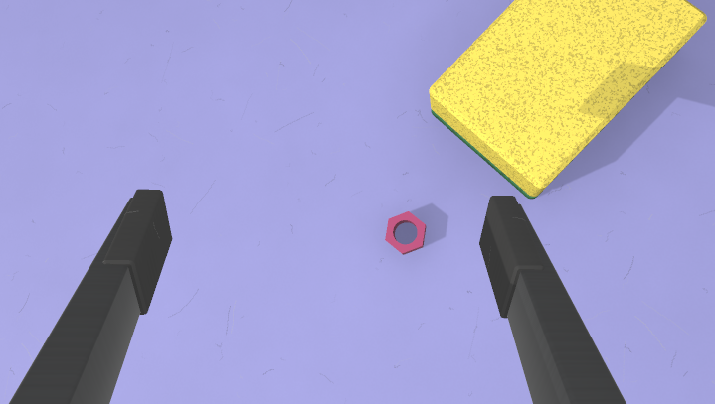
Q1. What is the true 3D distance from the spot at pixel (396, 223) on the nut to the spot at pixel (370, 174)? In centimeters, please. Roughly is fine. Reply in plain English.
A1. The distance is about 3 centimeters.

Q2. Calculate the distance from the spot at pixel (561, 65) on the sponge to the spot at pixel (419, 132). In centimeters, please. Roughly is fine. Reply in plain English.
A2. approx 7 centimeters

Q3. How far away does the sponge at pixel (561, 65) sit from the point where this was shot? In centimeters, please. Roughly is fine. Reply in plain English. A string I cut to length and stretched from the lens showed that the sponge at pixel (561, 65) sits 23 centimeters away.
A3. From what you told me, 23 centimeters.

